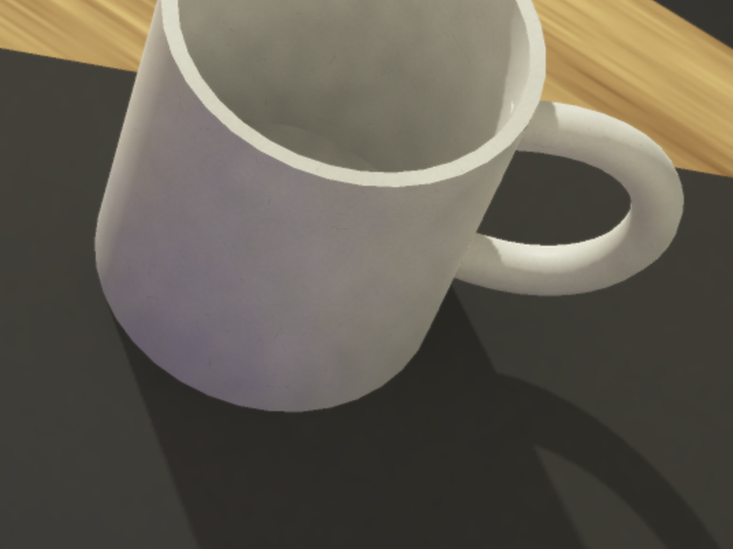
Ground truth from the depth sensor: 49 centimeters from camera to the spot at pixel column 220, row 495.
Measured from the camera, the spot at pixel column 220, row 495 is 49 centimeters away.
